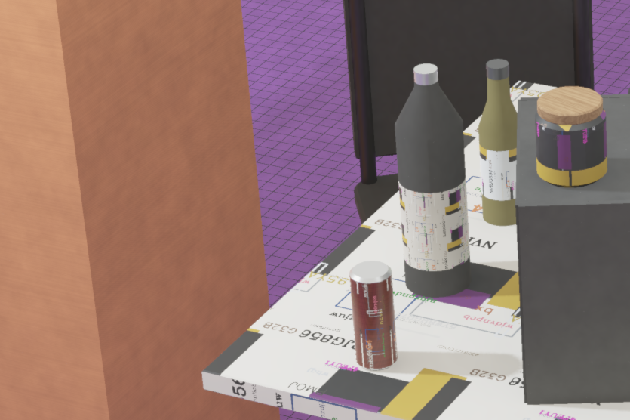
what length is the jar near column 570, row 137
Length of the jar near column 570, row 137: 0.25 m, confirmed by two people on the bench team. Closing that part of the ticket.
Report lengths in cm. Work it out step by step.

Real size: about 25.0 cm (your figure)
Answer: 25.0 cm
